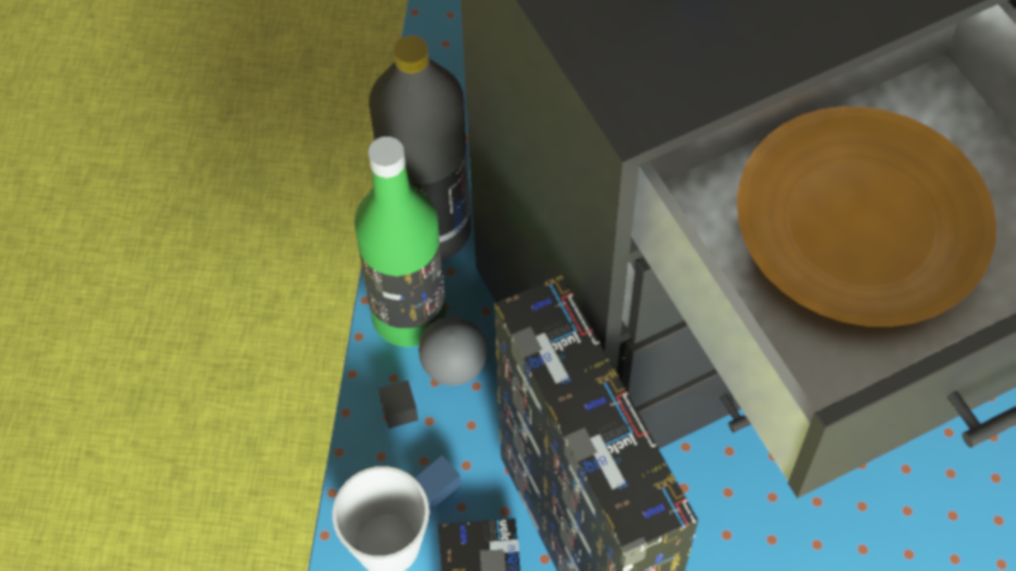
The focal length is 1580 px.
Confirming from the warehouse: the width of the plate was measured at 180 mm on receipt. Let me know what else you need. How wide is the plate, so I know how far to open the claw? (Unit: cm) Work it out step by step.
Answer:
Real size ≈ 18.0 cm (from the question)
So the width is 18.0 cm.
